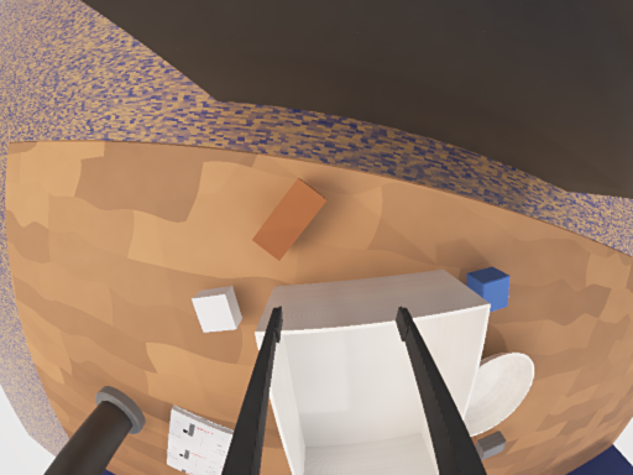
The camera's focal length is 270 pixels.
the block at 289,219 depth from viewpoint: 0.21 m
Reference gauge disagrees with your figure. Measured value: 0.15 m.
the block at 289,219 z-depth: 0.15 m
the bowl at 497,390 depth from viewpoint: 0.2 m
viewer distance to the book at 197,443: 0.21 m
